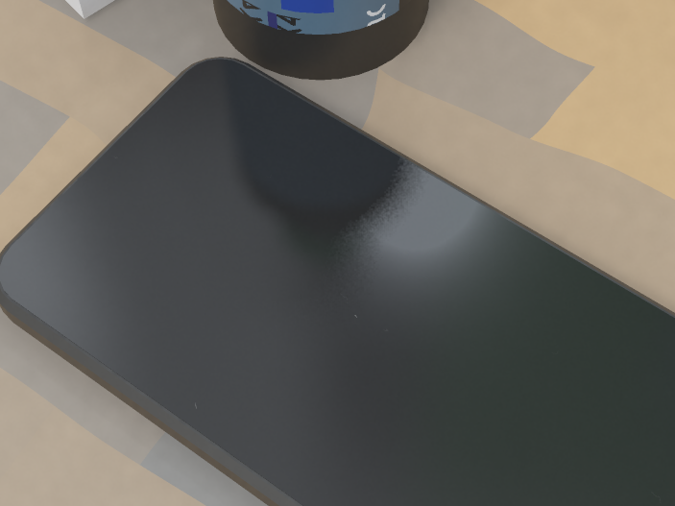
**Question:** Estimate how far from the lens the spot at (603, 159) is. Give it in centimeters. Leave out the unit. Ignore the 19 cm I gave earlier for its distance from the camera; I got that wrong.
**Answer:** 24.8

